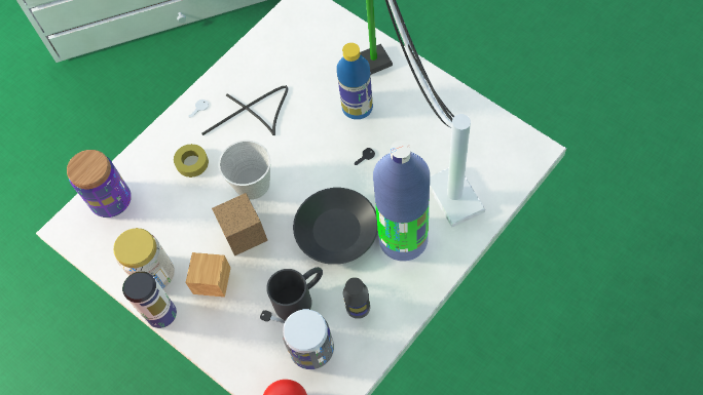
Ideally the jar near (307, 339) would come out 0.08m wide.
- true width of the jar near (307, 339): 0.07m
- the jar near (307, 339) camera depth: 1.33m
